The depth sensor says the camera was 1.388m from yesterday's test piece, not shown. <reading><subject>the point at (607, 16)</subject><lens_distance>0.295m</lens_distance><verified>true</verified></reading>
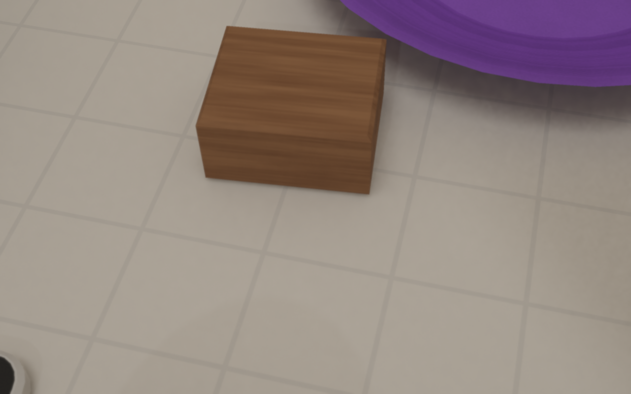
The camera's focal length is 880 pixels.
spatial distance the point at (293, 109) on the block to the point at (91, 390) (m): 0.091
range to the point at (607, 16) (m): 0.295
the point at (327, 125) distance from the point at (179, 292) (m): 0.06
